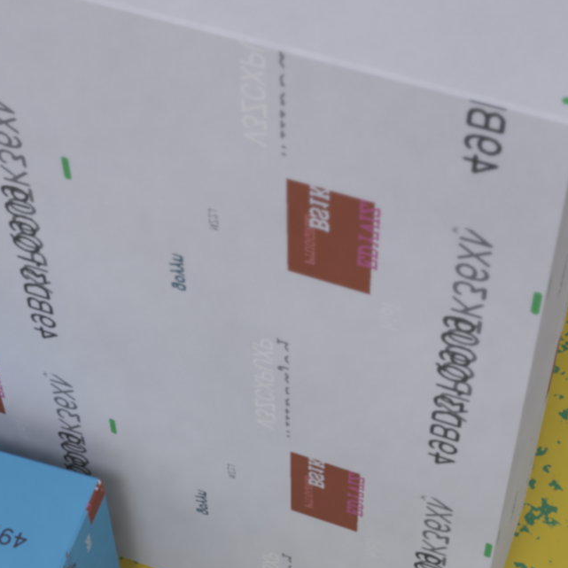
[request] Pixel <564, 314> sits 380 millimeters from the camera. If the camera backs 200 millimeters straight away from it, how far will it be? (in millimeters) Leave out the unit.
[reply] 580
